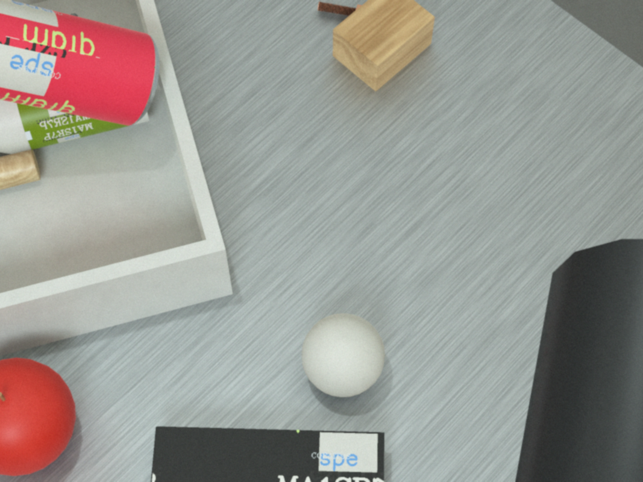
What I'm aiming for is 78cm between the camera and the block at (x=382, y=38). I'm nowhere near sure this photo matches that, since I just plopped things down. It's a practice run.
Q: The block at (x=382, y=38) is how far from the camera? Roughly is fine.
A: That's 95cm.
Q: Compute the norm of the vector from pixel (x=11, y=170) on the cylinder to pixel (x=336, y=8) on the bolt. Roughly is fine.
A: That's roughly 29cm.
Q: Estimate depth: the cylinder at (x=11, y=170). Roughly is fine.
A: 91cm, roughly.
